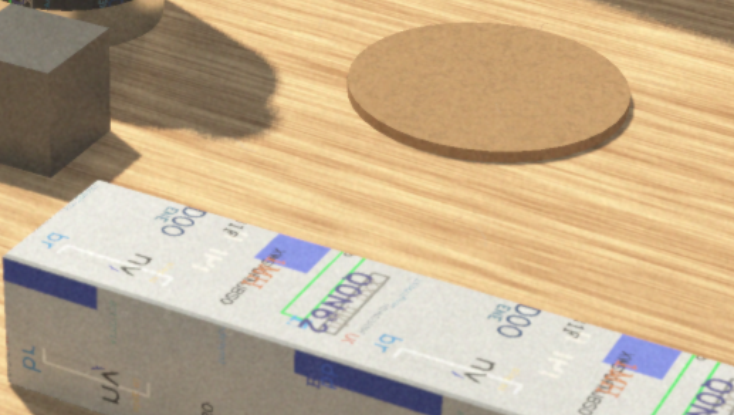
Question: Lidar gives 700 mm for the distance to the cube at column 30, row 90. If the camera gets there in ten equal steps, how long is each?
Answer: 70 mm

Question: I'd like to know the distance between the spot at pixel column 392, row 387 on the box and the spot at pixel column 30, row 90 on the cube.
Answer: 197 mm

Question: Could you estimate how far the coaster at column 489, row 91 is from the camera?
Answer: 767 mm

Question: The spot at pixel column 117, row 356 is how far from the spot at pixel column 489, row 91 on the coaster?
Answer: 218 mm

